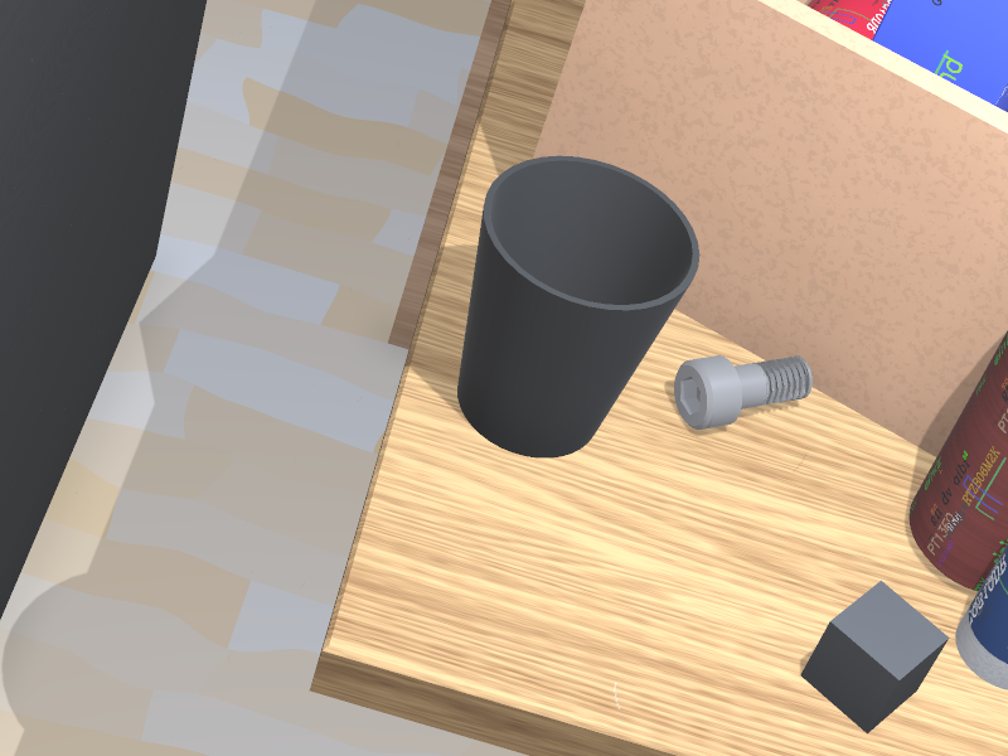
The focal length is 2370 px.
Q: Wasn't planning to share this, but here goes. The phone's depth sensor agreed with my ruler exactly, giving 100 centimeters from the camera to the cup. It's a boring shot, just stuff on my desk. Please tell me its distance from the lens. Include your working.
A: Depth = 100.0 cm, as given
No estimate is needed, so the answer is 100.0 cm.
